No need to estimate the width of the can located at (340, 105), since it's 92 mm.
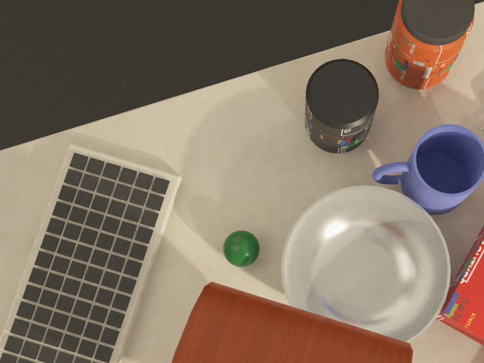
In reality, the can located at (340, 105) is 92 mm wide.
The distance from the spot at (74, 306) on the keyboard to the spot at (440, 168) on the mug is 553 mm.
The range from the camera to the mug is 1268 mm.
